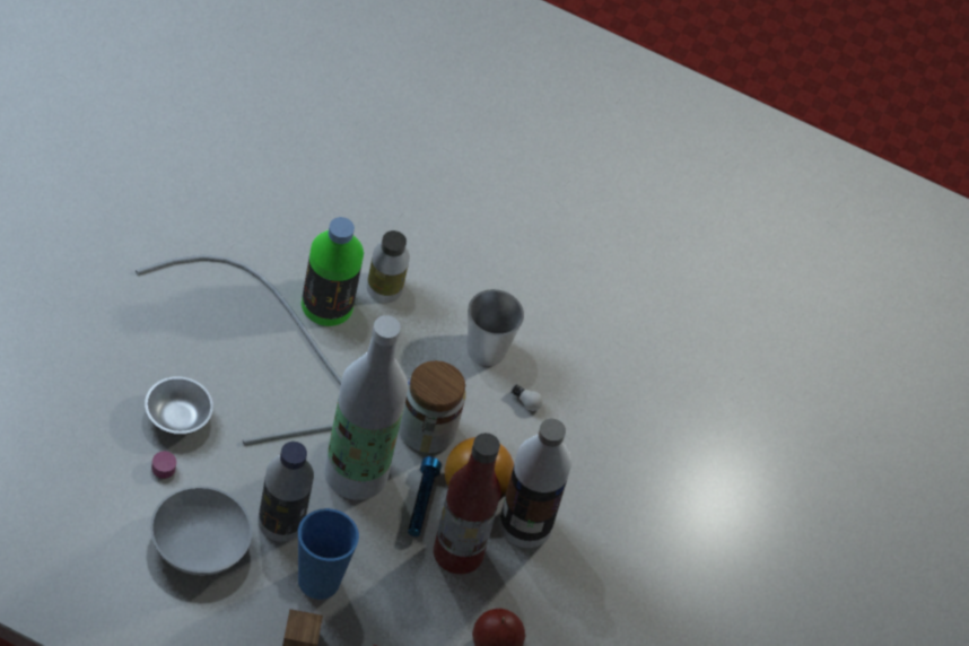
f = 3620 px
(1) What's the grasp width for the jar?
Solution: ~0.07 metres
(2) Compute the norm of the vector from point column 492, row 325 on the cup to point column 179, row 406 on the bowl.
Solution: ~0.4 metres
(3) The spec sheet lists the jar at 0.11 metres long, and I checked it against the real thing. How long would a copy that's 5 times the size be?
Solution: 0.55 metres
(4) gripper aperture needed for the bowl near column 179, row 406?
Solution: ~0.08 metres
